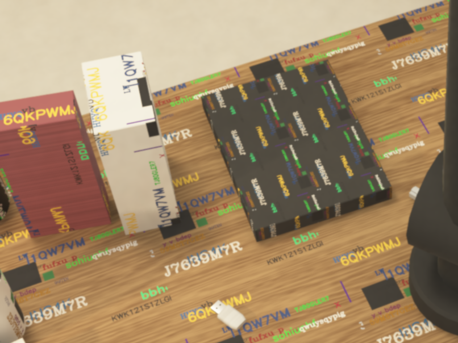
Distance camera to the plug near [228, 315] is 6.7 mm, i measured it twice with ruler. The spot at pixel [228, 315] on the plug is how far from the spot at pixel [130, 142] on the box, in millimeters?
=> Around 203 mm
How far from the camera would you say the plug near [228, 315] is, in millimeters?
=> It looks closer to 1143 mm, so I'd double-check that 6.7 mm.
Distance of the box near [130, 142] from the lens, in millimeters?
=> Around 1091 mm
